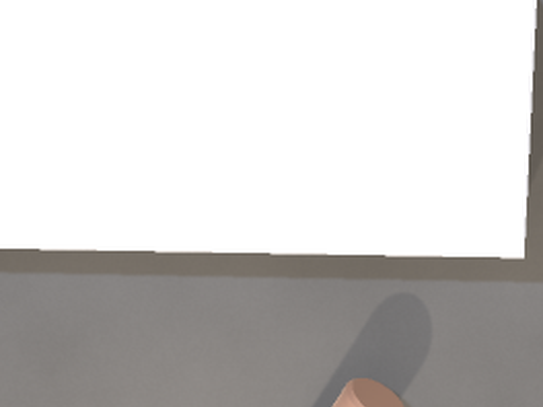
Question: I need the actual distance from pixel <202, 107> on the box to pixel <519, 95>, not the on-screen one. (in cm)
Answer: 5.9 cm or so.

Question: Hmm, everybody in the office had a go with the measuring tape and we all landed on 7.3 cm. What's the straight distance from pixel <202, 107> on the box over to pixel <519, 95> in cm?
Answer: I get 7.3 cm.

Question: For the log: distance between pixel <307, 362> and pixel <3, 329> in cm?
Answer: 8.7 cm

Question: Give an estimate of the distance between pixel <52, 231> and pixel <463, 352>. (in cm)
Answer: Straight line: 11.4 cm.

